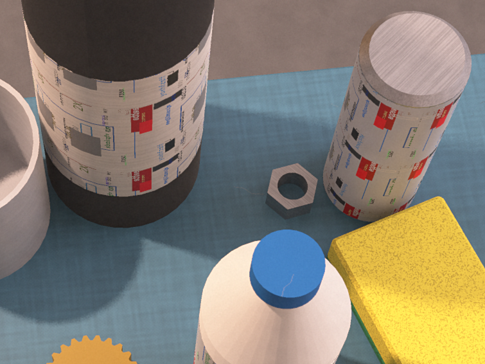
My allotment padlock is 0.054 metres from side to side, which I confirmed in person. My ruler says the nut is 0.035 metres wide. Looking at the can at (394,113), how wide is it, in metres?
0.071 metres
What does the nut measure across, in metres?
0.035 metres
